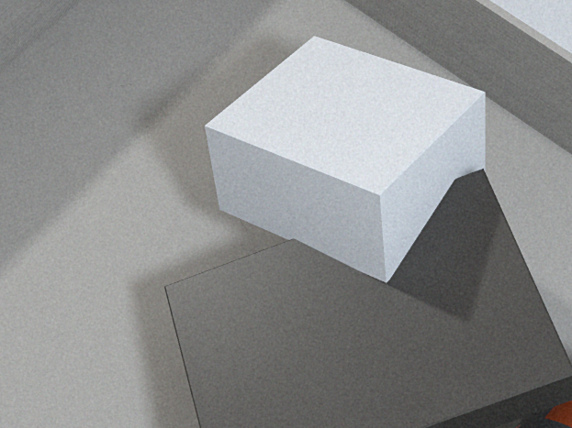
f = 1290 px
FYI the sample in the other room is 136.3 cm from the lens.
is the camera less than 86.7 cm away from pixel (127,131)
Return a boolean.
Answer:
true
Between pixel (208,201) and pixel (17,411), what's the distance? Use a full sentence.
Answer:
Measured point to point, pixel (208,201) and pixel (17,411) are 14.7 cm apart.
